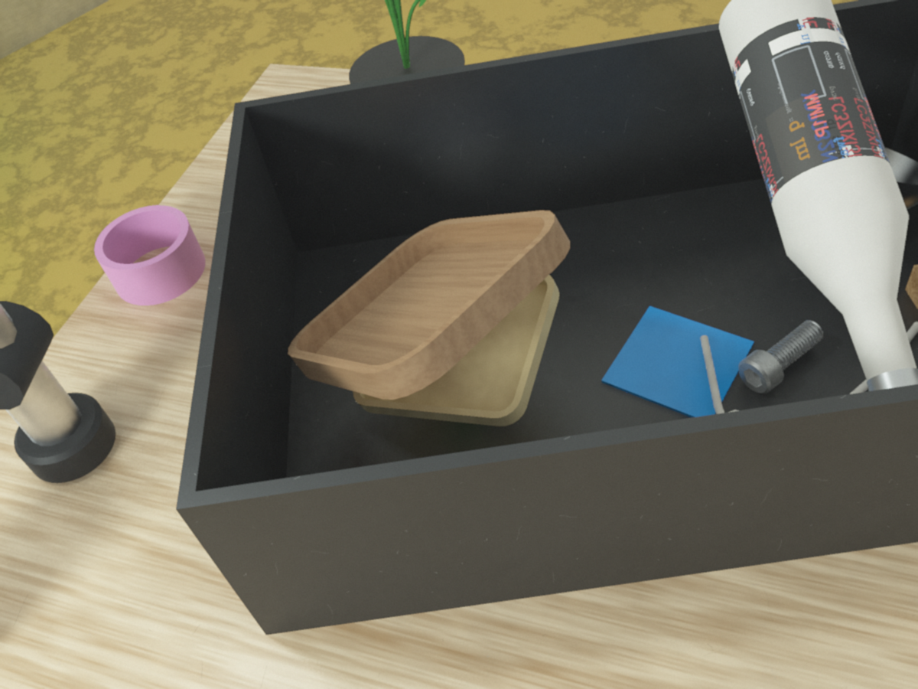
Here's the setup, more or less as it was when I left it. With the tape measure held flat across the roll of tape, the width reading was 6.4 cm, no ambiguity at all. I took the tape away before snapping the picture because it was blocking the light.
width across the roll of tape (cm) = 6.4
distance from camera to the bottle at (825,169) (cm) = 40.1
